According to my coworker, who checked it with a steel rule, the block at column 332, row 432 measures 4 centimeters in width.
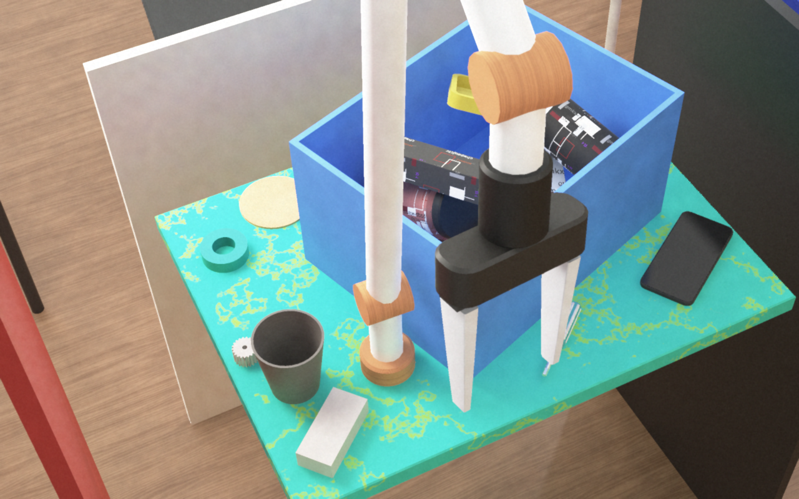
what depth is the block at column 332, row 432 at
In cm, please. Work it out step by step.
Physical span ≈ 4.0 cm (as stated)
Endpoints: (313, 421), (351, 442)
Span in the image = √((351 - 313)² + (442 - 421)²) = 43 px
Focal length ≈ 1190 px
Distance from the camera = focal length × physical span / span in the image = 1190 × 4.0 / 43 = 110.7 cm
